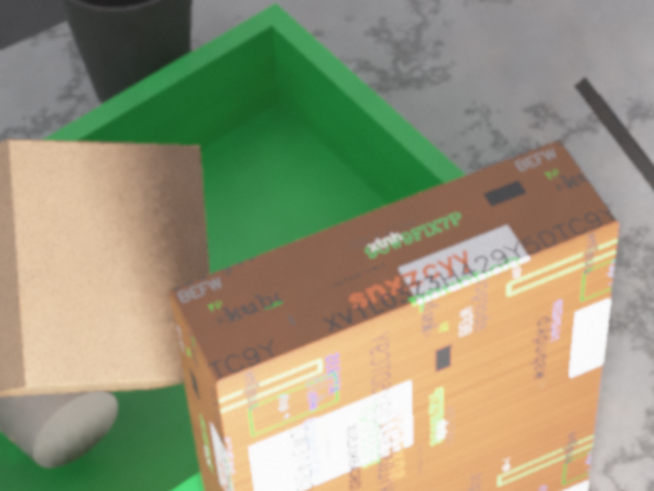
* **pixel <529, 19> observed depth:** 1342 millimeters.
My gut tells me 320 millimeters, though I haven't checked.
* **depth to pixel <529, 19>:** 1342 millimeters.
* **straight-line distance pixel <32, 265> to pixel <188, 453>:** 183 millimeters.
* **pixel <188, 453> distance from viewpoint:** 1142 millimeters.
